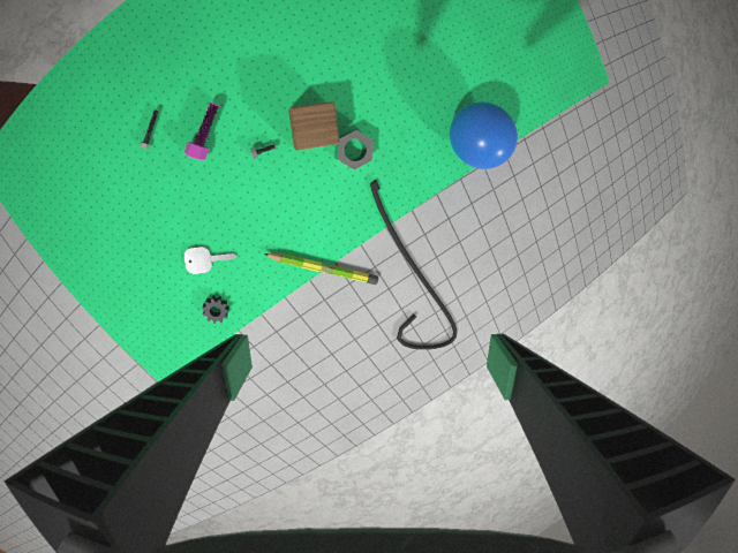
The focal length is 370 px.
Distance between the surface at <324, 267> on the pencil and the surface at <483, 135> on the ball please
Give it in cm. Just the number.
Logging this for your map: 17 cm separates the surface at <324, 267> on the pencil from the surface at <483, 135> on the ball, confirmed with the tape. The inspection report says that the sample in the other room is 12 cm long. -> 17
